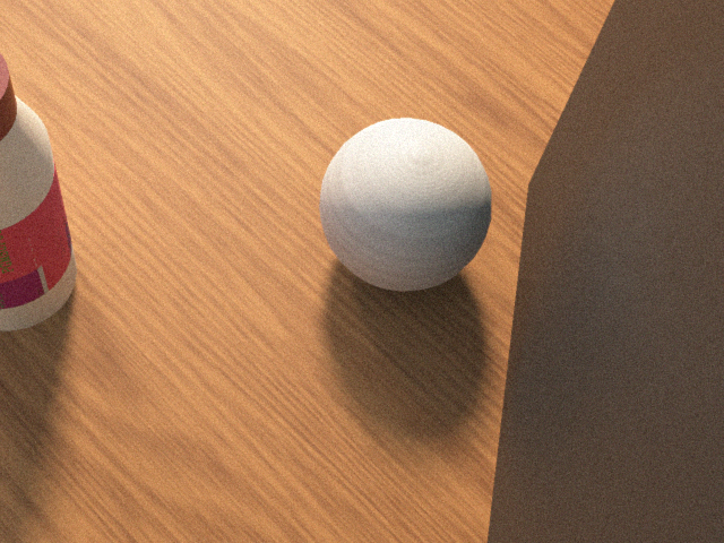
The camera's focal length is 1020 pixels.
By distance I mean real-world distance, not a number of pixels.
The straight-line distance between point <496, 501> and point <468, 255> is 3 in.
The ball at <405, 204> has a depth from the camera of 12.2 in.
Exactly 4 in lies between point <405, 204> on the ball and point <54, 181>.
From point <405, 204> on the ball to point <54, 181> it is 4 in.
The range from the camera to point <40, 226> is 11.4 in.
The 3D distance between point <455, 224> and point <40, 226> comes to 4.8 in.
